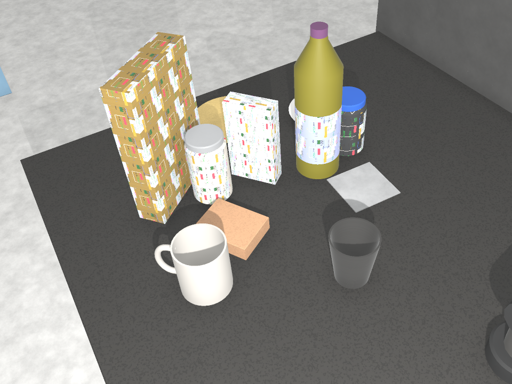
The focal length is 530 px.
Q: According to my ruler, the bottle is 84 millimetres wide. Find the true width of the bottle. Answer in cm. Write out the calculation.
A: True size ≈ 8.4 cm (your figure)
Answer: 8.4 cm
